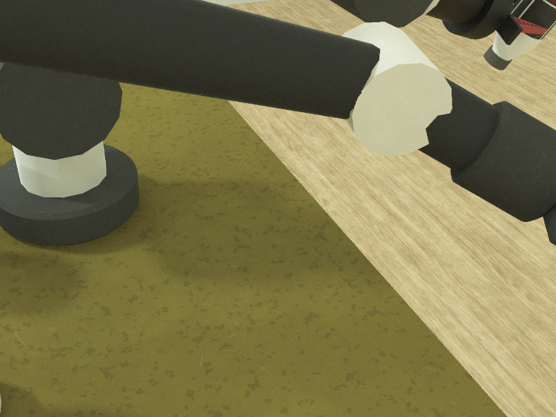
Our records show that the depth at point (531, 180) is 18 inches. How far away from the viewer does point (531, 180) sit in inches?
18 inches

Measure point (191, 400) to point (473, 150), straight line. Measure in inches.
10.7 inches

